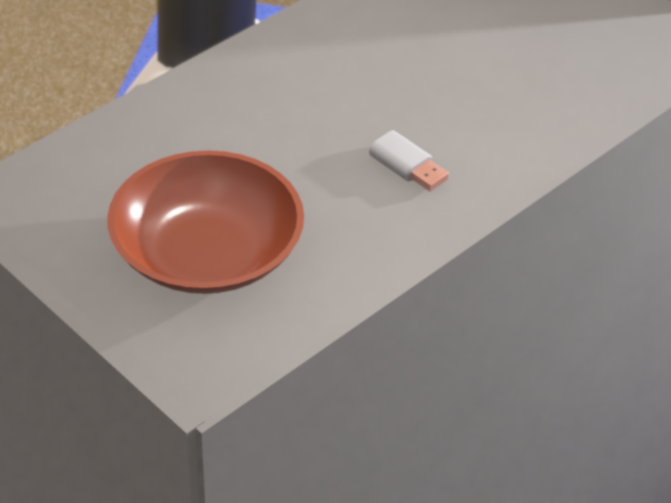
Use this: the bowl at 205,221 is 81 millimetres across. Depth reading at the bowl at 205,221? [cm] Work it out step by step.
Physical size = 8.1 cm (from the question)
Edges: (107, 221), (303, 221)
Size in pixels = 303 - 107 = 196 px
Focal length ≈ 1600 px
Depth = focal length · physical size / size in pixels = 1600 · 8.1 / 196 = 66.1 cm
